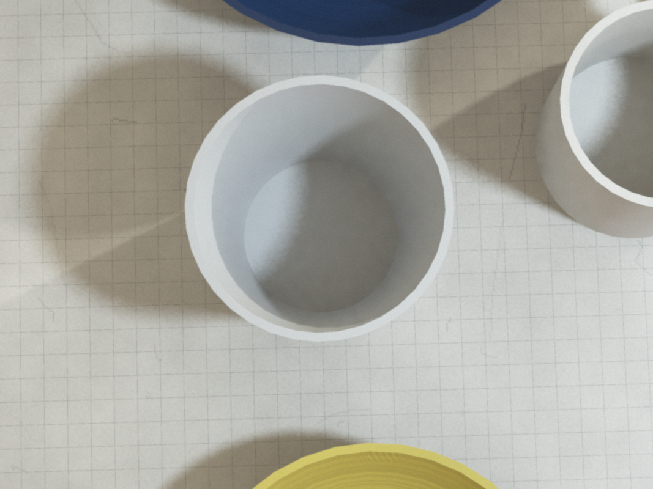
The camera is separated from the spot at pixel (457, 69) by 0.723 metres.
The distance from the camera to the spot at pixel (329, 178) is 0.713 metres.
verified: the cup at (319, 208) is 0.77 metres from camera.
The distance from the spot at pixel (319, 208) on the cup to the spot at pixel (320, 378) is 0.069 metres.
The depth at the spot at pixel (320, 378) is 0.765 metres.
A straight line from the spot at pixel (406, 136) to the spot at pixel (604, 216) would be 0.089 metres long.
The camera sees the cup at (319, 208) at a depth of 0.77 metres.
